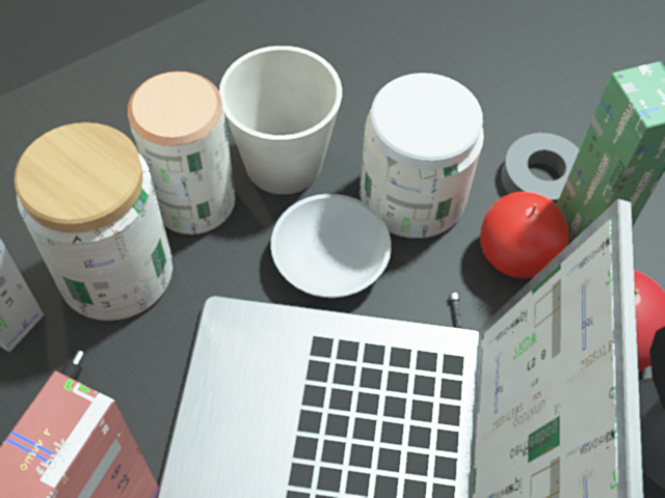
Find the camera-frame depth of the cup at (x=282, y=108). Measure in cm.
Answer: 73.4 cm or so.
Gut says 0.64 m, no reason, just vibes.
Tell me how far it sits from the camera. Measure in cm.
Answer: Looks like 73.4 cm.
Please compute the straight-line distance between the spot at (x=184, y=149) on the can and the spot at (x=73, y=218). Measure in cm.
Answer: It comes to 9.6 cm.
